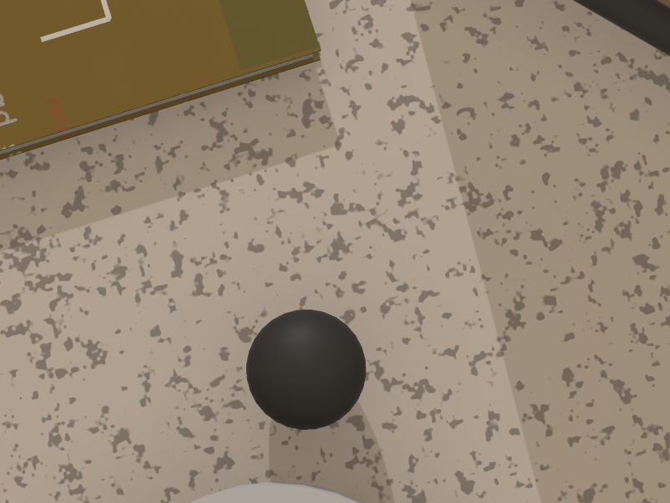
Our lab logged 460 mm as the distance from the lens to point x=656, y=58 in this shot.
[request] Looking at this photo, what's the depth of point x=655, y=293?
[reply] Around 452 mm
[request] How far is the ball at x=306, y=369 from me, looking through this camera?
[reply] Around 417 mm
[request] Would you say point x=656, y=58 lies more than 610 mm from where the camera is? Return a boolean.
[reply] False
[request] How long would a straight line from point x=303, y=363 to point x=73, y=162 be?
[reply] Around 91 mm
